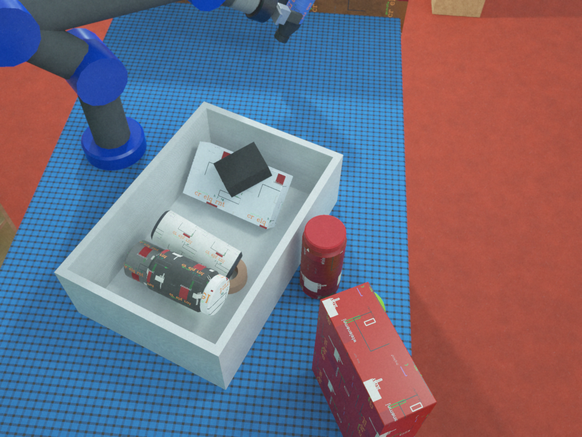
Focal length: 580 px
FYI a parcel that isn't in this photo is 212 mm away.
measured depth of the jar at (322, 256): 796 mm
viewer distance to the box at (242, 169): 910 mm
